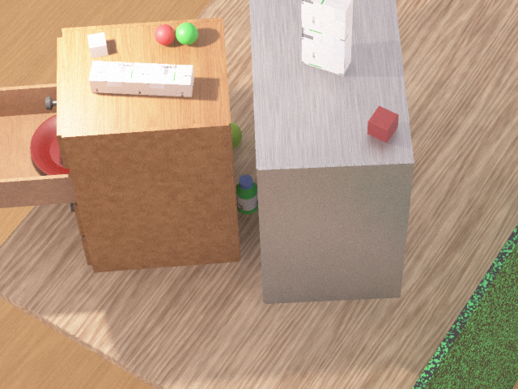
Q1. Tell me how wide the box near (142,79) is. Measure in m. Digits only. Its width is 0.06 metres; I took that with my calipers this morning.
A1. 0.06

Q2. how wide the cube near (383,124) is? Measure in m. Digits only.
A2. 0.05

